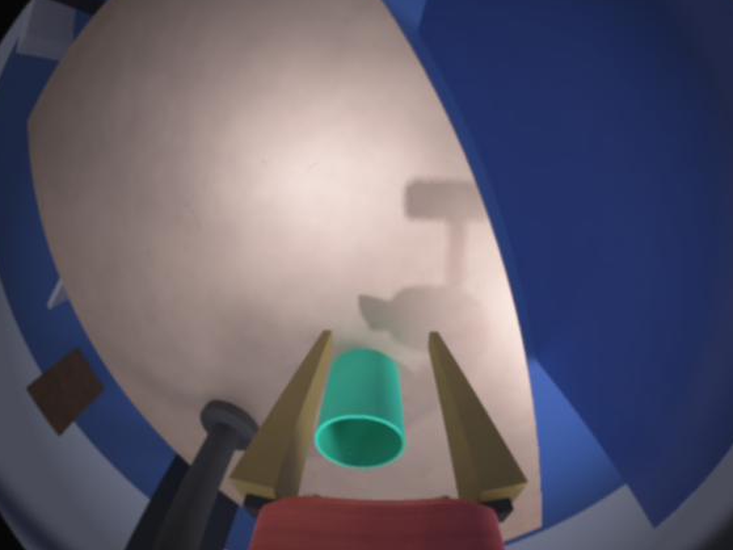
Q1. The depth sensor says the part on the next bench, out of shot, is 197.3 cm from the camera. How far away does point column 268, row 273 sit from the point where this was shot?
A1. Approximately 26 cm.

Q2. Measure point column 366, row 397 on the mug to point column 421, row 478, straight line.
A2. About 28.2 cm apart.

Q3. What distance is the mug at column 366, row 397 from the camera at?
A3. 21 cm from the camera.

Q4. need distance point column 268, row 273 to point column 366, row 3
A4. 28.3 cm or so.

